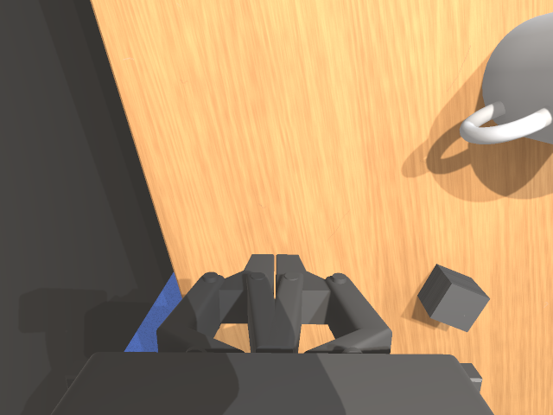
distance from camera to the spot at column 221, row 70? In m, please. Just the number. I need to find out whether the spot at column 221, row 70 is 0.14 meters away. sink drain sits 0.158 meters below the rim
0.282
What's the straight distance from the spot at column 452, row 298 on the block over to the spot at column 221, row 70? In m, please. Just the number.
0.244
